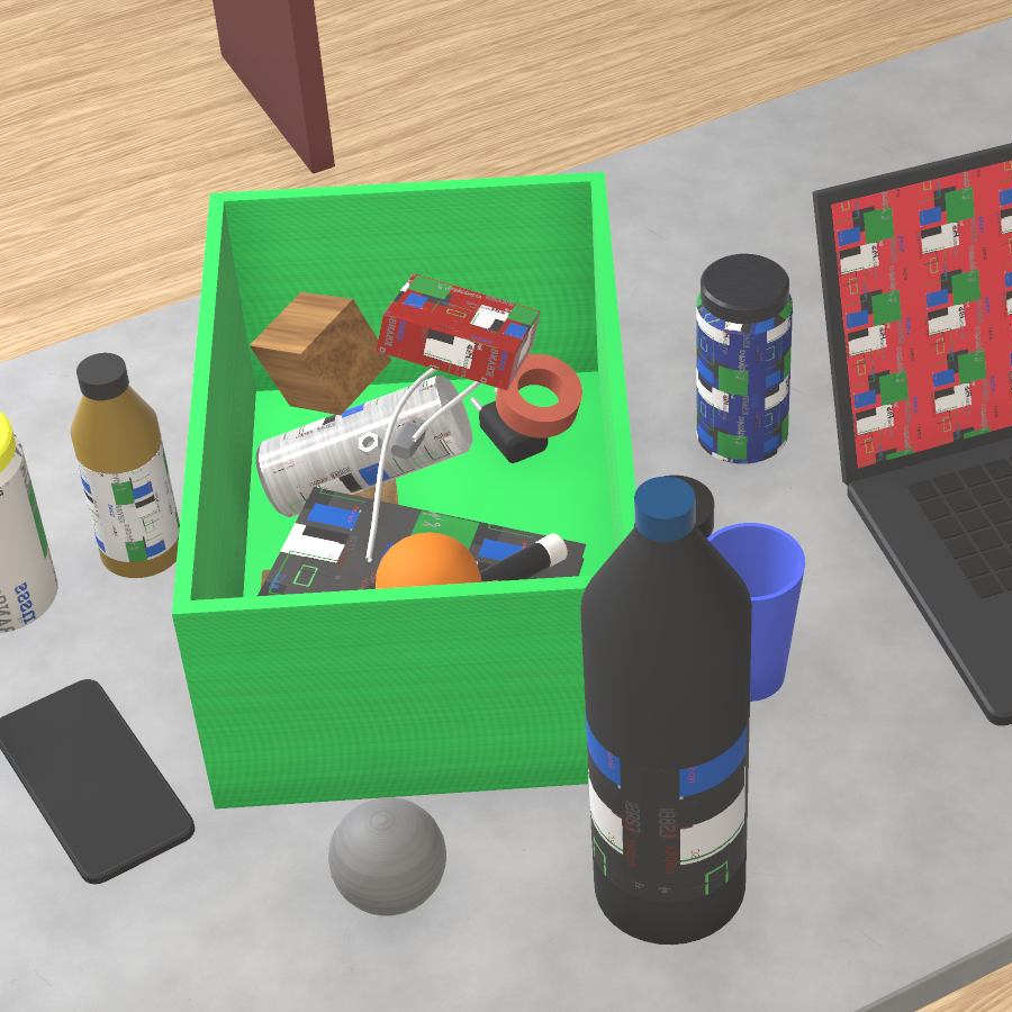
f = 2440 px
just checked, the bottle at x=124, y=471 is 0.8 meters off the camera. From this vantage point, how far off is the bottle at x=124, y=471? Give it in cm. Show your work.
Distance from the camera = 80.0 cm (as stated)
Answer: 80.0 cm
